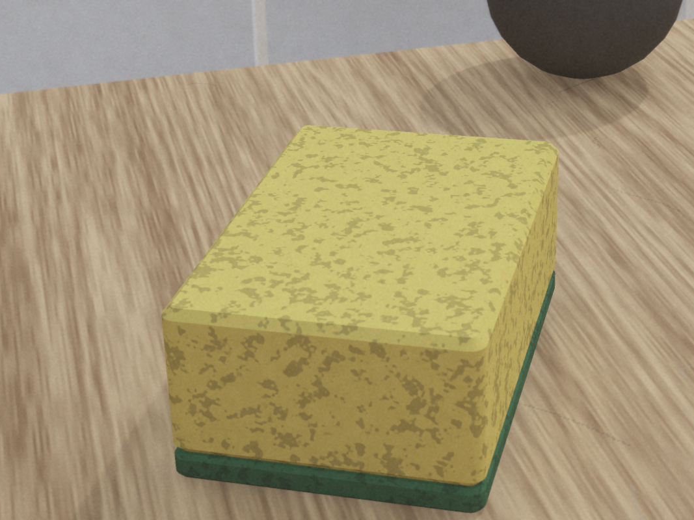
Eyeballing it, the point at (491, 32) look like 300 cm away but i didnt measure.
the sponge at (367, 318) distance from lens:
32 cm
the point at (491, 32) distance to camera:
286 cm
